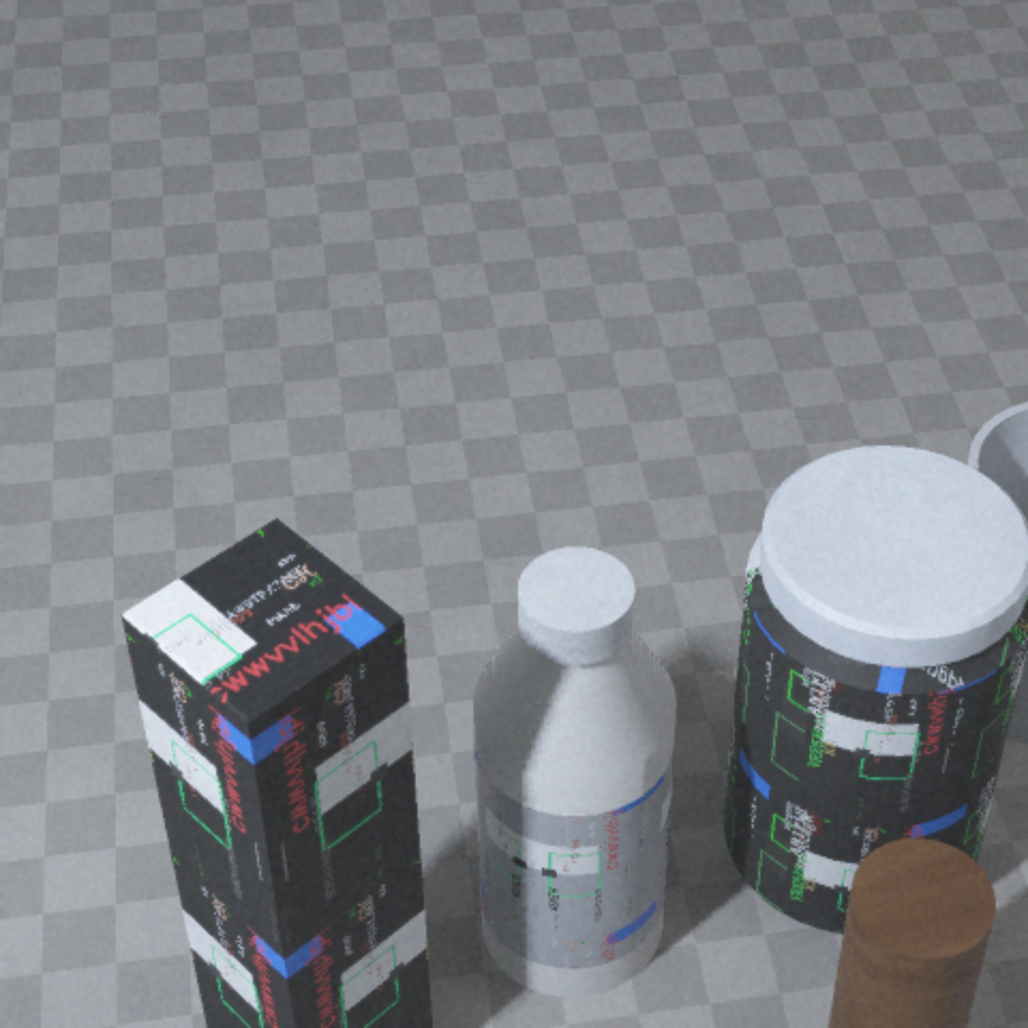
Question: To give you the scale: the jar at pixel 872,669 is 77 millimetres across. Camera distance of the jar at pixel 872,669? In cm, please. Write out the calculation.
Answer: True size = 7.7 cm (your figure)
Edges: (739, 659), (1010, 721)
Apparent size = √((1010 - 739)² + (721 - 659)²) = 278 px
Focal length ≈ 2120 px
Depth = focal length × true size / apparent size = 2120 × 7.7 / 278 = 58.7 cm
